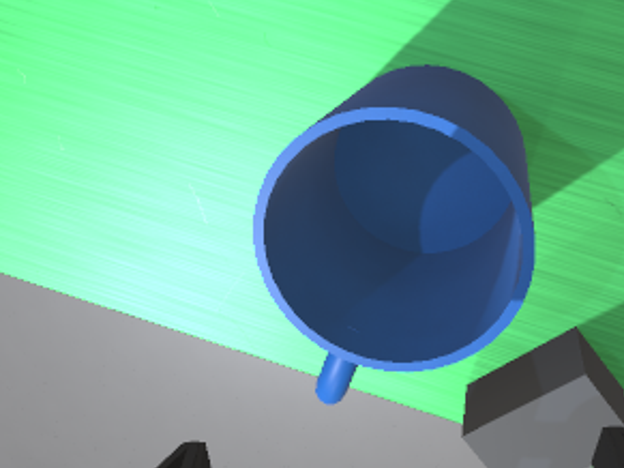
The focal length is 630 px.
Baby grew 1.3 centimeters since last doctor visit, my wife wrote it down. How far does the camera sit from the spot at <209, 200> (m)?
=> 0.26 m
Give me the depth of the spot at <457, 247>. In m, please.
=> 0.233 m
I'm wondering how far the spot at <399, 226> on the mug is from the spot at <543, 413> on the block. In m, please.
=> 0.083 m
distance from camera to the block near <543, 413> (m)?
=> 0.217 m
